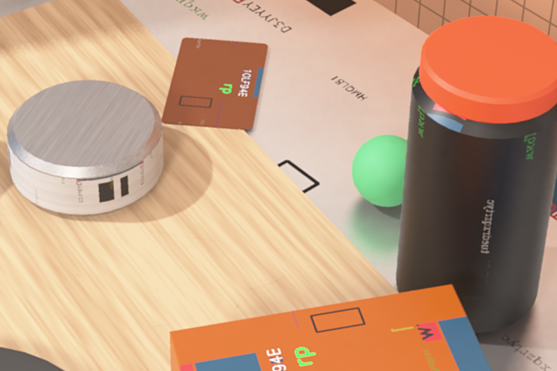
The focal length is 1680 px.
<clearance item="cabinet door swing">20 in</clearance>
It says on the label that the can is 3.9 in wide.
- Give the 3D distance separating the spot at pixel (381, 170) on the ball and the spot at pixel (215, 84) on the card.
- About 7.1 in.
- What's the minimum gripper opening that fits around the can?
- 3.9 in.
